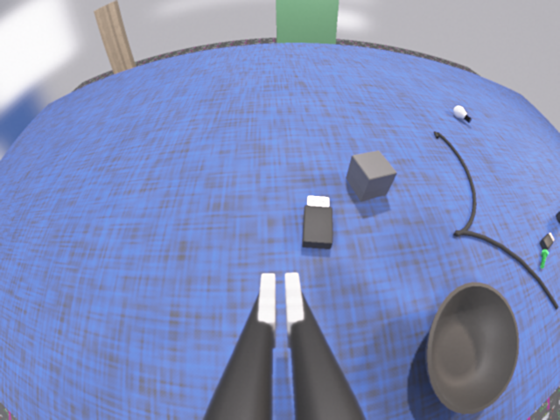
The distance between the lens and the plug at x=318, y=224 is 0.17m.
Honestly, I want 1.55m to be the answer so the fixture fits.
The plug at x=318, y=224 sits 0.17m from the camera.
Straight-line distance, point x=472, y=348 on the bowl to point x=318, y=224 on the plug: 0.16m.
